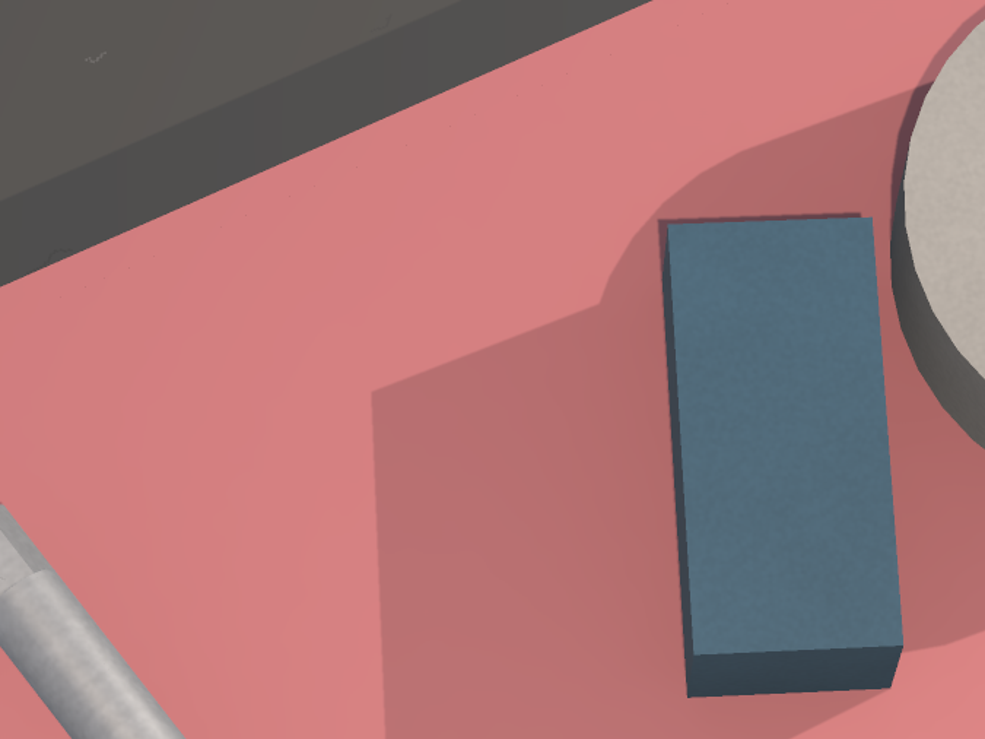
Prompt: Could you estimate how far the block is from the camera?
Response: 51.8 cm

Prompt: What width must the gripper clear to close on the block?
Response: 2.4 cm

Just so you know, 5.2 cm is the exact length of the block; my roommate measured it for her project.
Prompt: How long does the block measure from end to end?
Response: 5.2 cm

